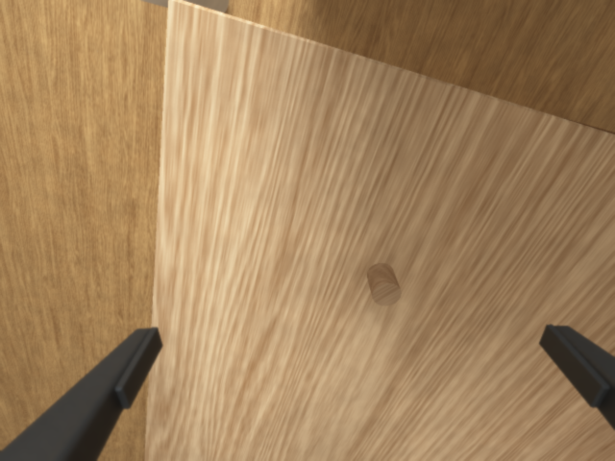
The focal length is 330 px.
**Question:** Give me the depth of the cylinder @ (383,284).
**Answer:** 32.2 cm

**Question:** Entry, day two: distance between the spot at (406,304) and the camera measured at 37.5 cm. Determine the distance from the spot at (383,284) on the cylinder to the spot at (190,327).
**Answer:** 23.4 cm

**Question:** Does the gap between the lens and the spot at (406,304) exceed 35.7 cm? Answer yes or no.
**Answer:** Yes

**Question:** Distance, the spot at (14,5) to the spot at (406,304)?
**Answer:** 105.5 cm

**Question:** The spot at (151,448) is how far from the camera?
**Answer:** 52.1 cm

